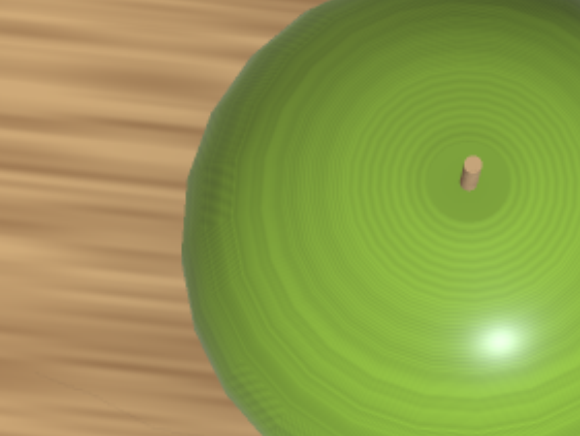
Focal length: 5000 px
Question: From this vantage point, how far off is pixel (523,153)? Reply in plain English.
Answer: Seen from the camera, pixel (523,153) lies at a depth of 70.2 centimeters.

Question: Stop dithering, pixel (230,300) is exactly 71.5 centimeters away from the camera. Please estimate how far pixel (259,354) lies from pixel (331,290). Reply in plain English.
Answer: From pixel (259,354) to pixel (331,290) it is 1.8 centimeters.

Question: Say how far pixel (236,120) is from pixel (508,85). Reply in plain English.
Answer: Measured point to point, pixel (236,120) and pixel (508,85) are 4.1 centimeters apart.

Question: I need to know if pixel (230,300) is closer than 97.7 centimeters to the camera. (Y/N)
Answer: Y

